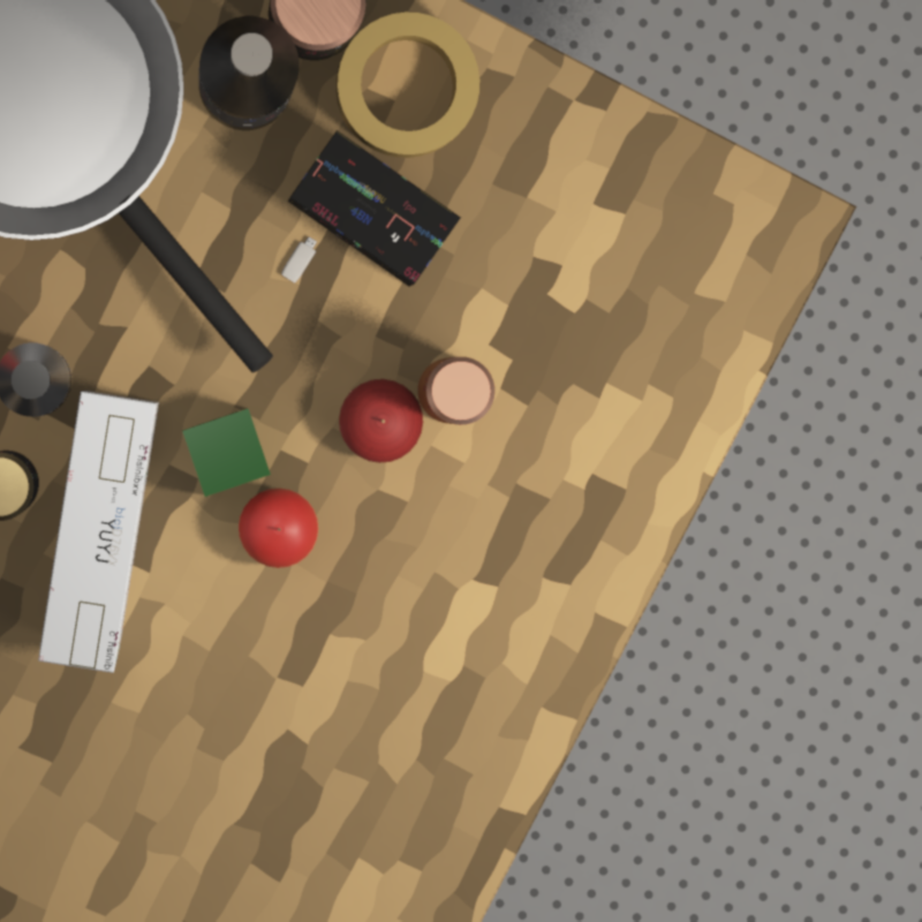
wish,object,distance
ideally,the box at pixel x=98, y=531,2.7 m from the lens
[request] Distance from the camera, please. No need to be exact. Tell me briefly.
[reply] Its depth is about 3.1 m.
